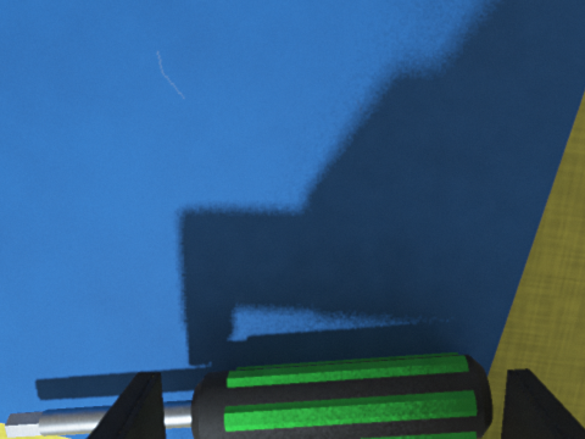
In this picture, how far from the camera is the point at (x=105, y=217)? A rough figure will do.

Roughly 0.14 m.

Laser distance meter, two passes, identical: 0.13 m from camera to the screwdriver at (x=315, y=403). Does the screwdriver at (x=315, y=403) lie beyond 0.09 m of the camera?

Yes.

